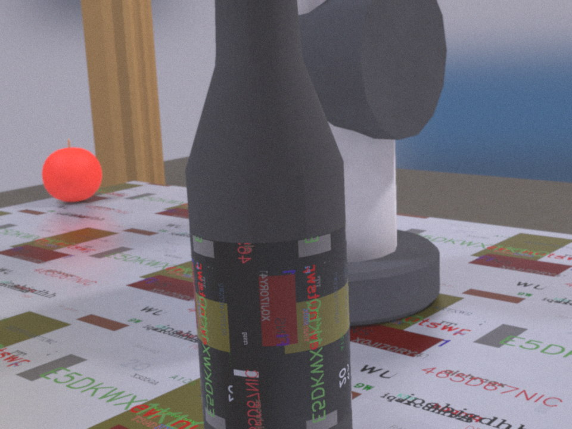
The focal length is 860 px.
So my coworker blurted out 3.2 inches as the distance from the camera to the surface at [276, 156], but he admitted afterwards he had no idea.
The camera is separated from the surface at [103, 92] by 162.4 inches.
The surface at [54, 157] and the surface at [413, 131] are 21.9 inches apart.
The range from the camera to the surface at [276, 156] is 11.7 inches.
